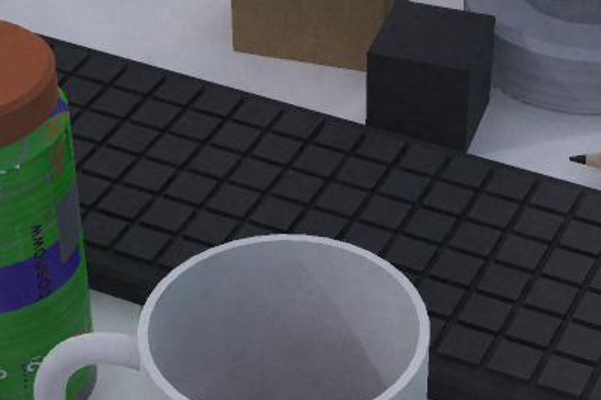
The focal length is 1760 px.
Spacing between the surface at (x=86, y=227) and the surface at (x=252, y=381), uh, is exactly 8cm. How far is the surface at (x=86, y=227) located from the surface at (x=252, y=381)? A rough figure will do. 8cm
